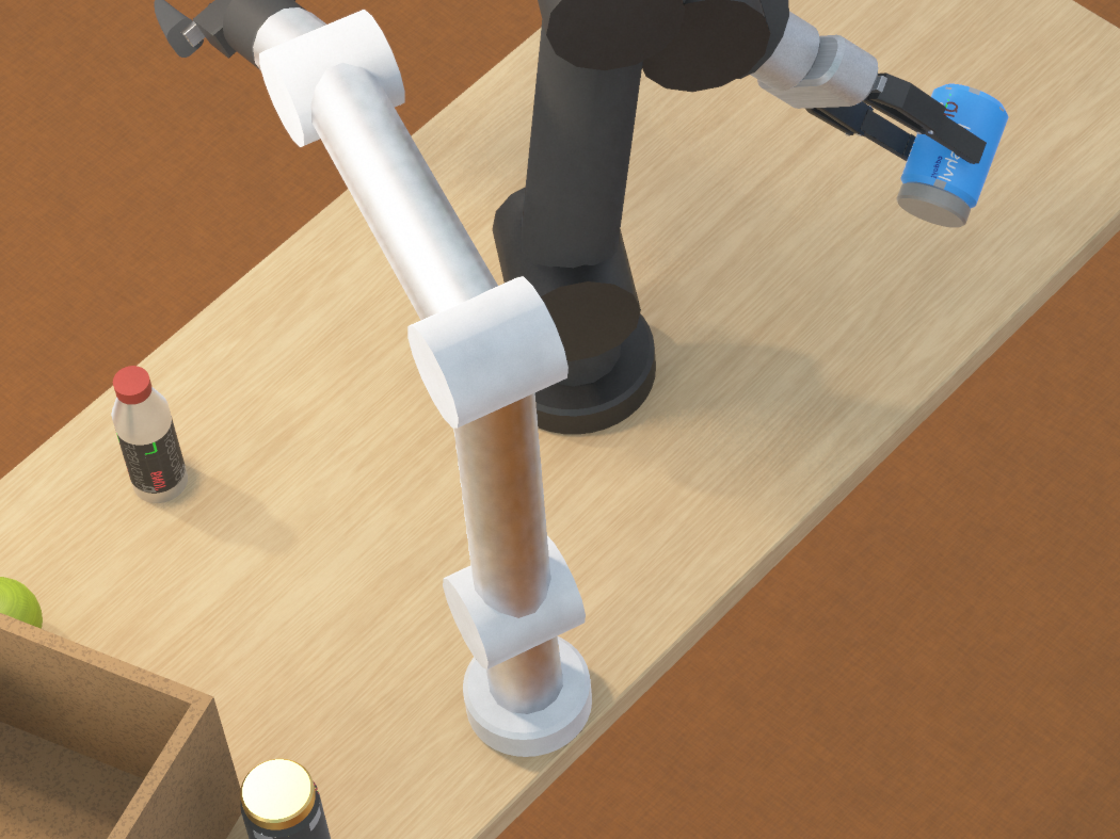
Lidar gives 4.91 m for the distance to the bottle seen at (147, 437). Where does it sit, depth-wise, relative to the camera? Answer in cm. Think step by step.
Depth = 491.0 cm, as given
No estimate is needed, so the answer is 491.0 cm.
